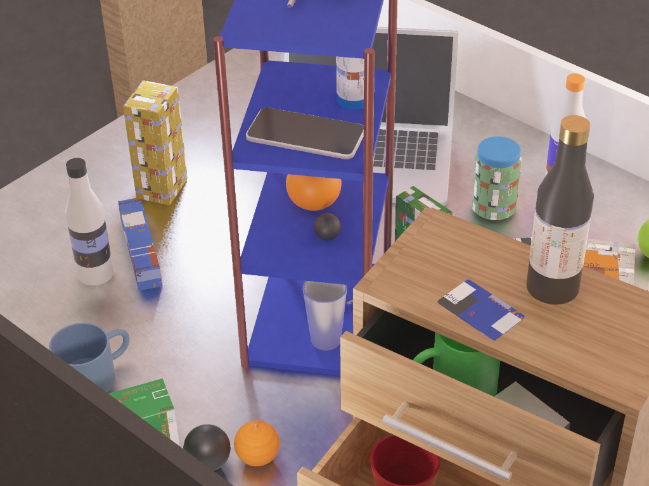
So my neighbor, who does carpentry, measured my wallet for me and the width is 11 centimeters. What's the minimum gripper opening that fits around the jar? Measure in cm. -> about 8 centimeters
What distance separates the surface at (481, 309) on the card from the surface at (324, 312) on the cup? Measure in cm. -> about 51 centimeters
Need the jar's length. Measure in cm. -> about 14 centimeters
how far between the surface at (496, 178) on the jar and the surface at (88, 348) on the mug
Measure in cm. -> about 73 centimeters
